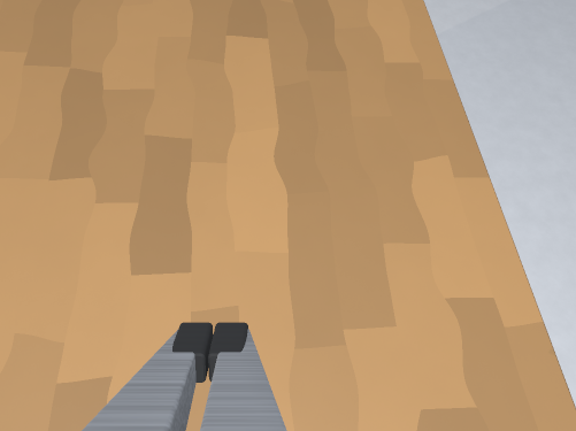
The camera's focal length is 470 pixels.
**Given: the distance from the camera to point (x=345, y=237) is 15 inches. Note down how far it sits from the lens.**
15 inches

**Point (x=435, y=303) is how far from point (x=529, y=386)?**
3.2 inches

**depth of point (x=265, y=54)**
19.2 inches

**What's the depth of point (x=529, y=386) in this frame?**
13.1 inches

